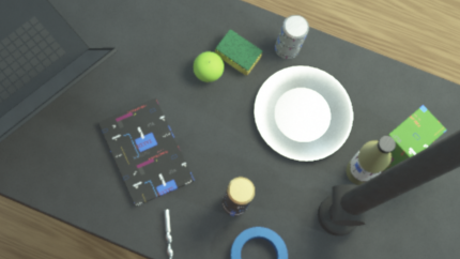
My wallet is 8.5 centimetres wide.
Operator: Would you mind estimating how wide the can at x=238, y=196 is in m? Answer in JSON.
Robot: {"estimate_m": 0.05}
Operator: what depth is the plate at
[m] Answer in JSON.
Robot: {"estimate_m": 2.07}
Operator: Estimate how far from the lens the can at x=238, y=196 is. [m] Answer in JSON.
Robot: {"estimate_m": 1.87}
